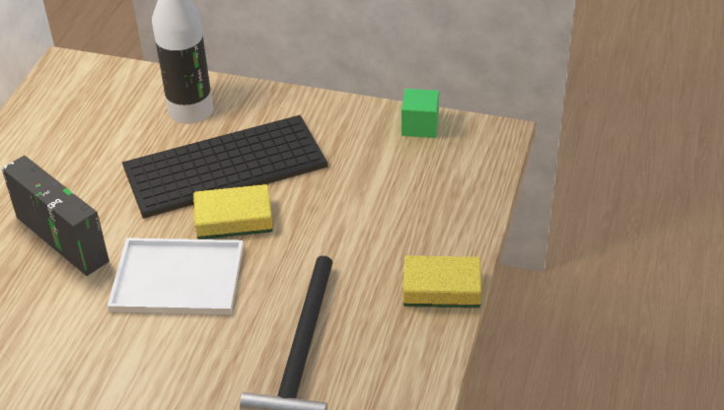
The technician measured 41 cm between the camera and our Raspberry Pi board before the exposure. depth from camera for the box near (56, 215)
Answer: around 169 cm
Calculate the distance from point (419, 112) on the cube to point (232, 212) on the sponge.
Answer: around 35 cm
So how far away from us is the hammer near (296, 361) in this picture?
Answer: around 158 cm
